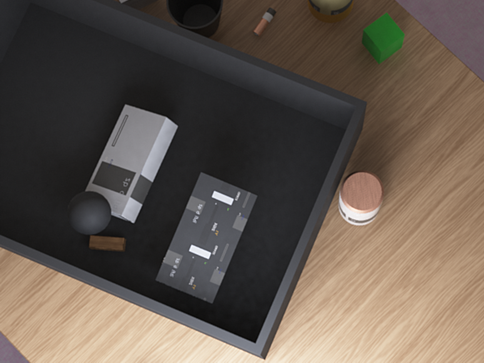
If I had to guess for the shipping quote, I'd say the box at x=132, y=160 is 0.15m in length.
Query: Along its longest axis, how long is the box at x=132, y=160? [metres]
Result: about 0.16m
